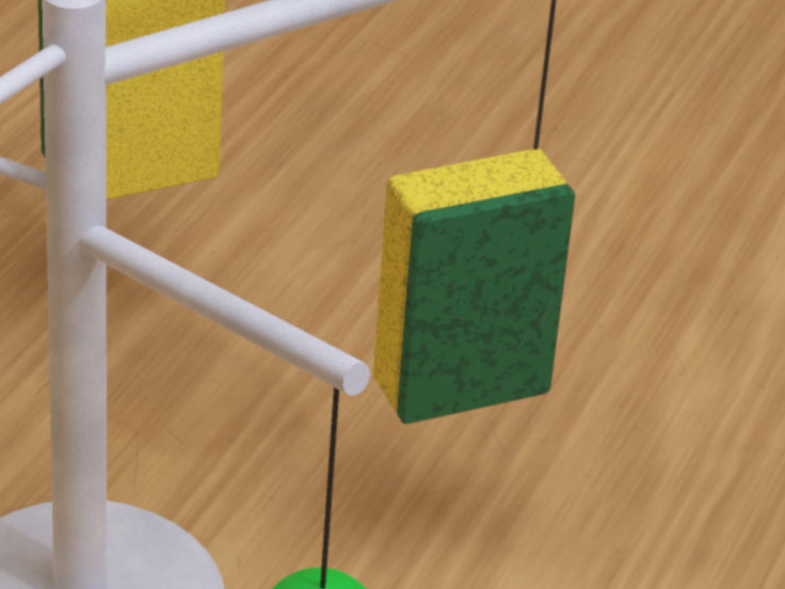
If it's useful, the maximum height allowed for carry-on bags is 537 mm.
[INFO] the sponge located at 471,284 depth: 870 mm.
